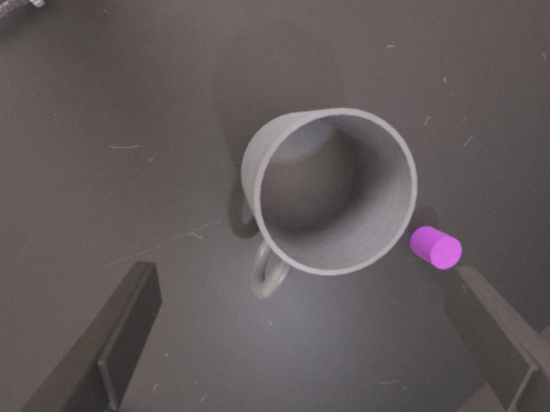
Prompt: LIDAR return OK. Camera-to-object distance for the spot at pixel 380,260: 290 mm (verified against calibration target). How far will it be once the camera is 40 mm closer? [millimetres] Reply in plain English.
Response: That would be 250 mm.

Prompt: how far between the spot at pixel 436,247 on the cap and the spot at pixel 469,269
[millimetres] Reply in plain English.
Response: Straight-line distance, the spot at pixel 436,247 on the cap to the spot at pixel 469,269: 182 mm.

